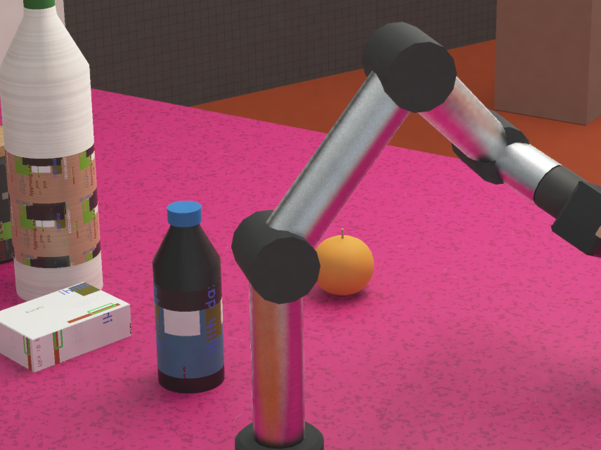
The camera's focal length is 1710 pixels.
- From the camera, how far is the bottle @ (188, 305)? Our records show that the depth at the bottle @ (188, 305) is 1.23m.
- 1.23m
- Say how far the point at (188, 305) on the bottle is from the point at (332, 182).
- 0.21m
